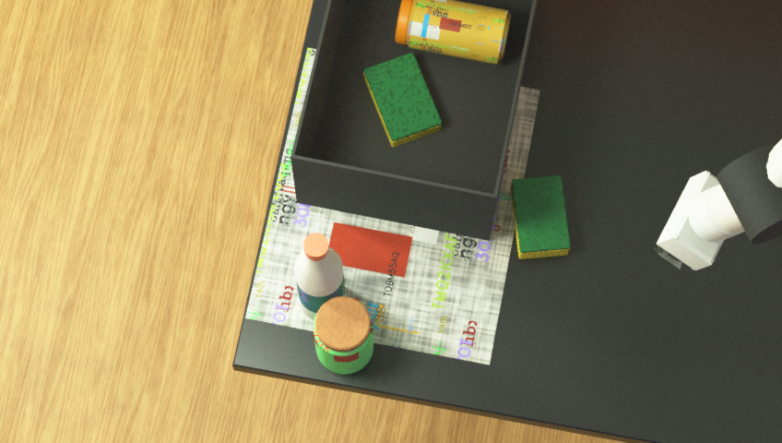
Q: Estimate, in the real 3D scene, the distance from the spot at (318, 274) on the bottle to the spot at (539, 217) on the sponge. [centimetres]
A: 34
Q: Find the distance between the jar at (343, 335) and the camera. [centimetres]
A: 229
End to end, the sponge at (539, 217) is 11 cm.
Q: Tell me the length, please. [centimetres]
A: 11
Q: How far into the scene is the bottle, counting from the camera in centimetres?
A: 235
